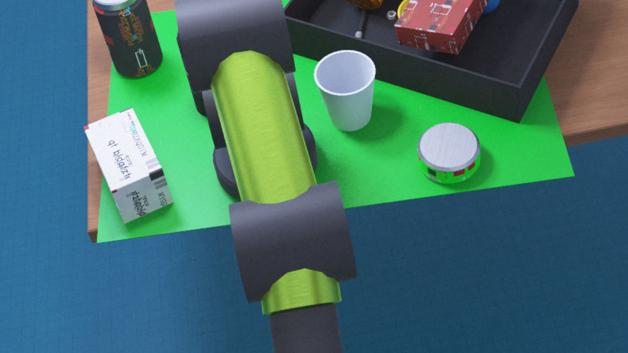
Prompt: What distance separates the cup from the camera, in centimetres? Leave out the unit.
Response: 155

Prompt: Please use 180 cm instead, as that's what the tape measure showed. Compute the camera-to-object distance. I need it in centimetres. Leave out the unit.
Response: 180

